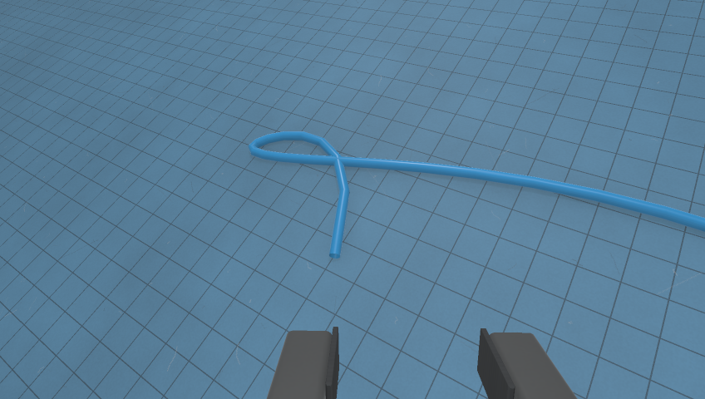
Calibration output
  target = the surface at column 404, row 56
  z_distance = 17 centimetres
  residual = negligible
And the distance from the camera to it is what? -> 17 centimetres
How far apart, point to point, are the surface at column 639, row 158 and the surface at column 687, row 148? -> ~1.3 centimetres
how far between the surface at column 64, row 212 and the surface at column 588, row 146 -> ~19 centimetres
